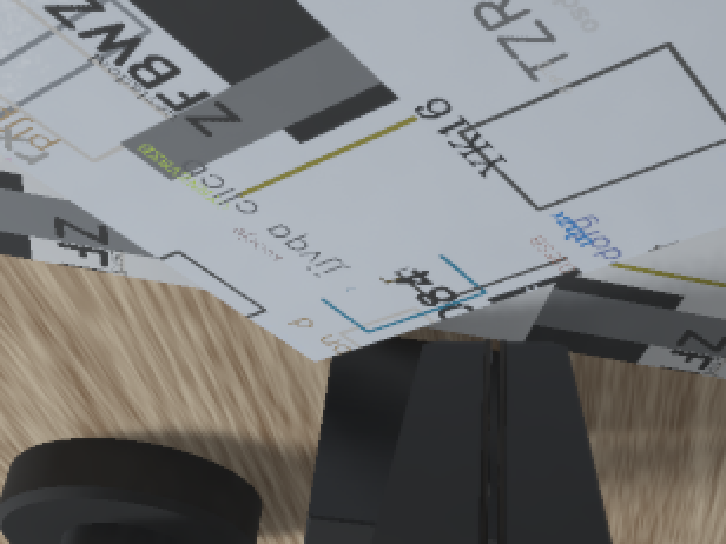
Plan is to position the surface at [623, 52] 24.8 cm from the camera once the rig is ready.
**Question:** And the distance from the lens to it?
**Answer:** 19.3 cm

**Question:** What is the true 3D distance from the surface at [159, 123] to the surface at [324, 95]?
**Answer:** 3.4 cm

